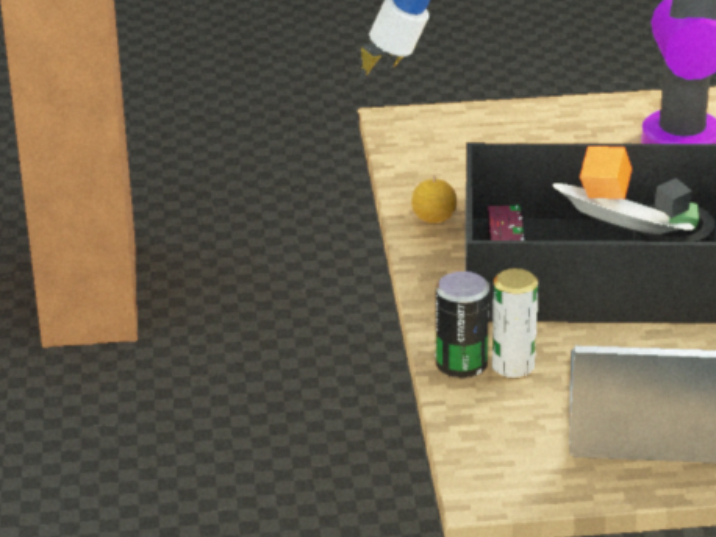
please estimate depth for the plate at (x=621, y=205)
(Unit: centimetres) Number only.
291
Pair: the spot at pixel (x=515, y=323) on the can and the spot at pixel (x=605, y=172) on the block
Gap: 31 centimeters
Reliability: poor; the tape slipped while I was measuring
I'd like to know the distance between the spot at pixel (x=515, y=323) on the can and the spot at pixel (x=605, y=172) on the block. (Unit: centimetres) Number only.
32
